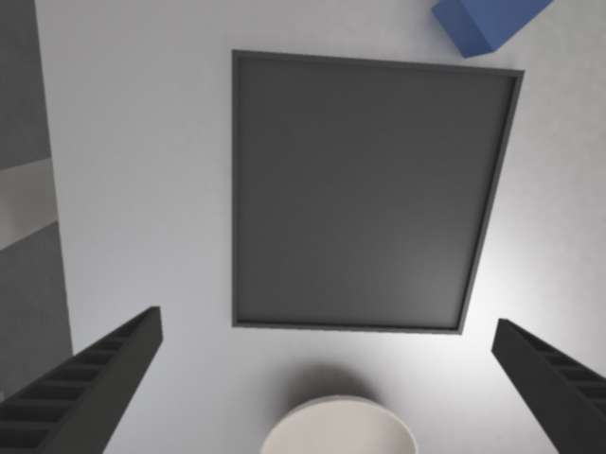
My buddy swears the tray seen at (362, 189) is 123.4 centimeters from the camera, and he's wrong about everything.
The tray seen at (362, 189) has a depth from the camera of 38.2 centimeters.
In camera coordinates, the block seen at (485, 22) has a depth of 28.8 centimeters.
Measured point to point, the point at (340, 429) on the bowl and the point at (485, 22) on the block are 47.4 centimeters apart.
